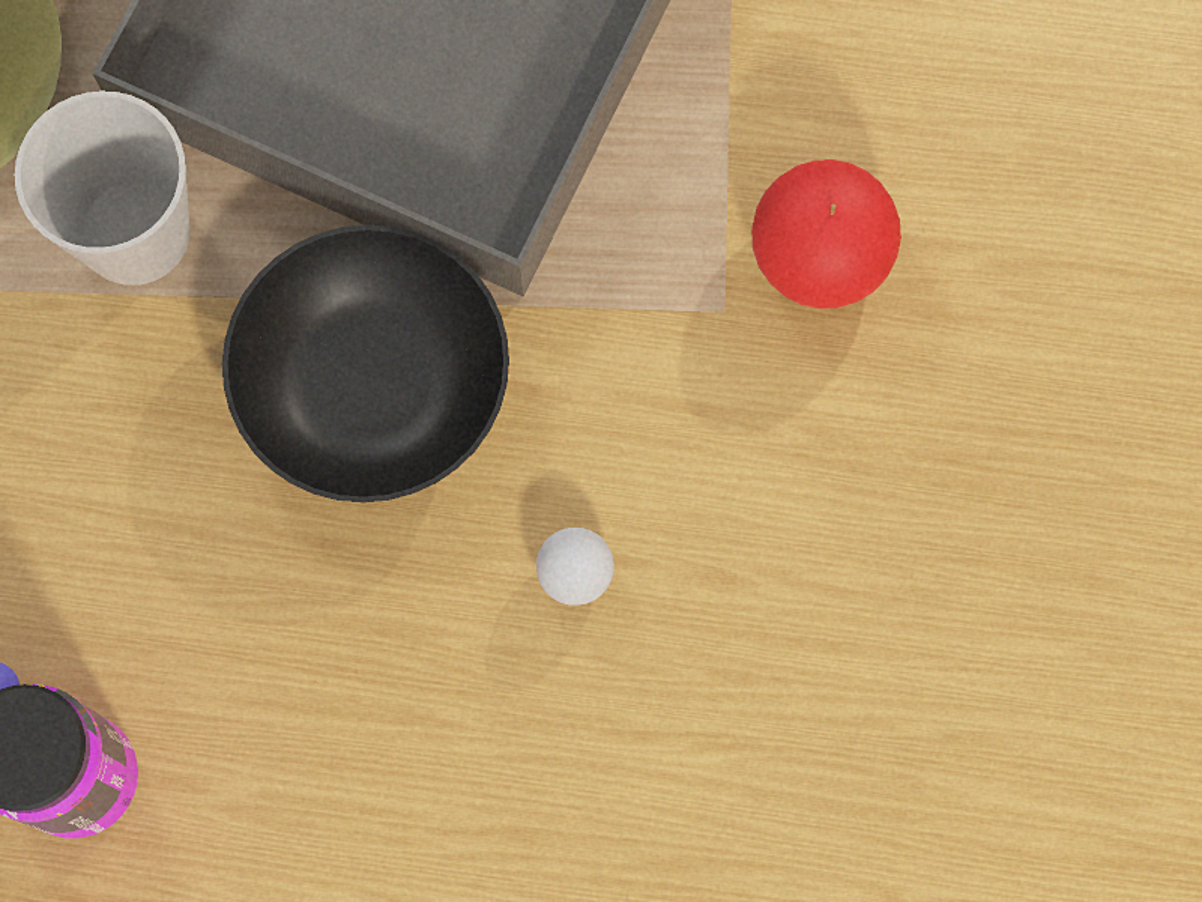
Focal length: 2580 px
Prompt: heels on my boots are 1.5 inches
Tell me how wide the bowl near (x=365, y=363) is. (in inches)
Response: about 5.8 inches

